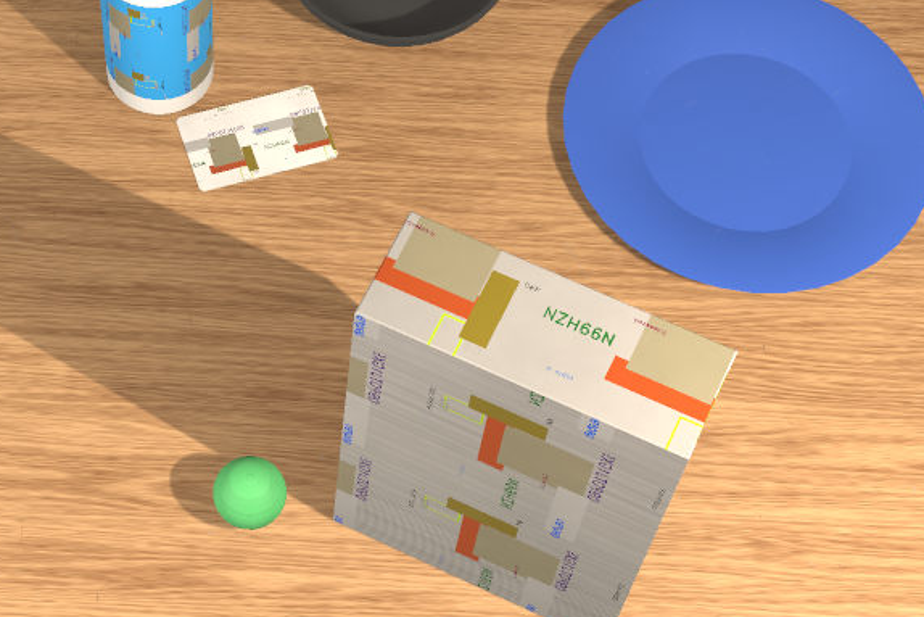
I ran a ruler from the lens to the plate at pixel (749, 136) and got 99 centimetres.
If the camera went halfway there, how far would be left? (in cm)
That would be 49.5 centimetres.
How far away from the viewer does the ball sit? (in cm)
Depth: 87.8 centimetres.
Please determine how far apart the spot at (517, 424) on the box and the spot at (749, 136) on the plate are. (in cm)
30.1 centimetres
